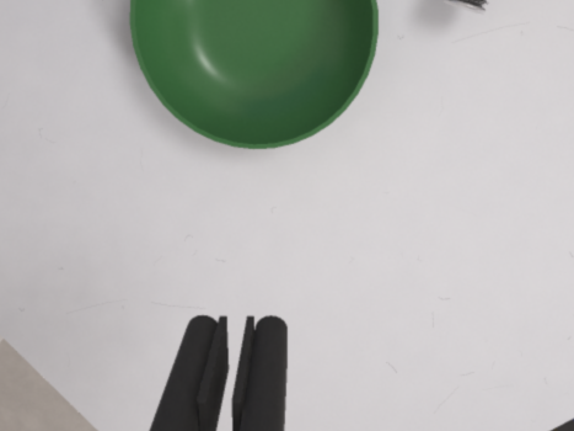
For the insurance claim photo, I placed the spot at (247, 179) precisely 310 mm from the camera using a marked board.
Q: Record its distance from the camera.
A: 310 mm
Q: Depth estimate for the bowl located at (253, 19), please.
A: 276 mm
